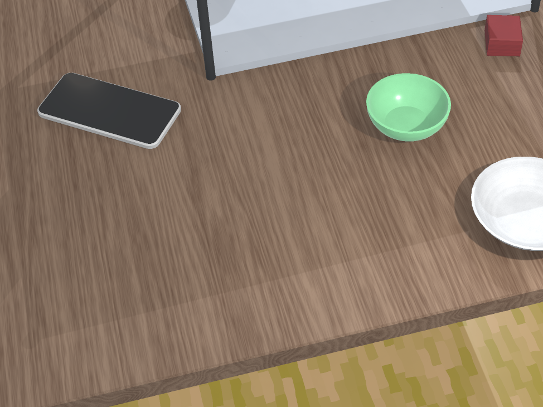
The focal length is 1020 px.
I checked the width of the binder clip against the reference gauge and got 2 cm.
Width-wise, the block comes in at 5 cm.
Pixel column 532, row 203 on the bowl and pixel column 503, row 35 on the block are 25 cm apart.
